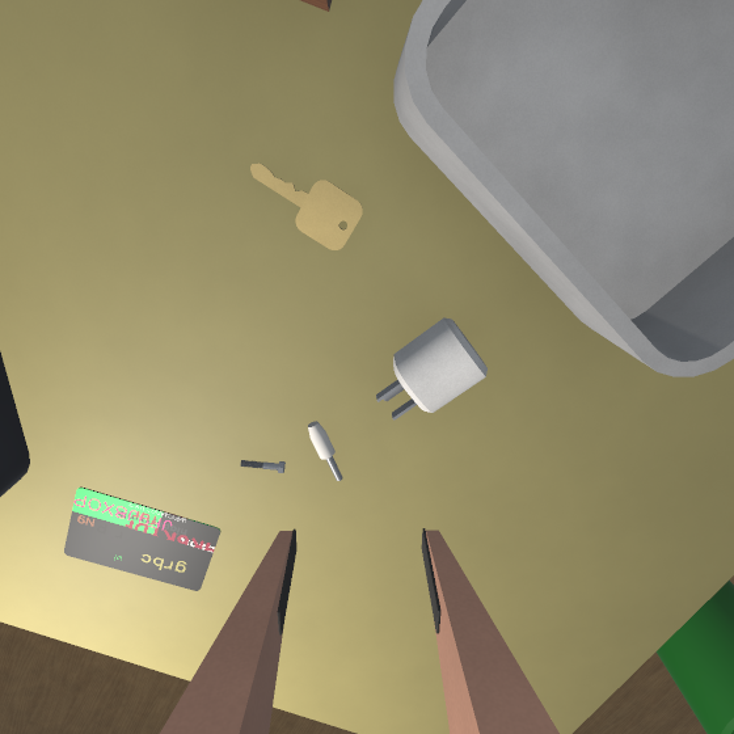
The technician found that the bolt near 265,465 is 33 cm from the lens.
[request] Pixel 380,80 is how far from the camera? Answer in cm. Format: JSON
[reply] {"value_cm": 25}
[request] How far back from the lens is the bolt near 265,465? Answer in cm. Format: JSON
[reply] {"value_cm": 33}
